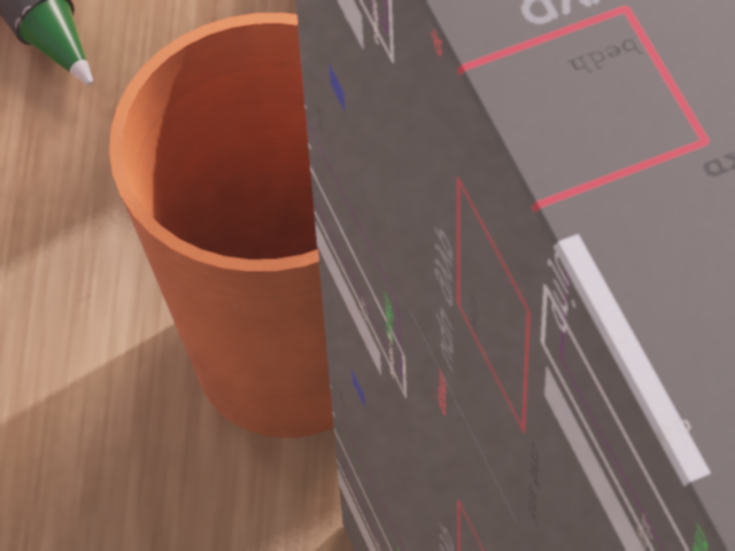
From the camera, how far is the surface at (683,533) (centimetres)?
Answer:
That's 34.8 centimeters.
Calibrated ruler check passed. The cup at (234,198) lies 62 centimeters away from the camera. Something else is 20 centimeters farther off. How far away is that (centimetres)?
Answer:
That would be 82 centimeters.
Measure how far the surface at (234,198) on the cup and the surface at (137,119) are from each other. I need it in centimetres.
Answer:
Straight line: 5.6 centimeters.
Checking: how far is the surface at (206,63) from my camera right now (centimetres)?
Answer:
That's 58.1 centimeters.
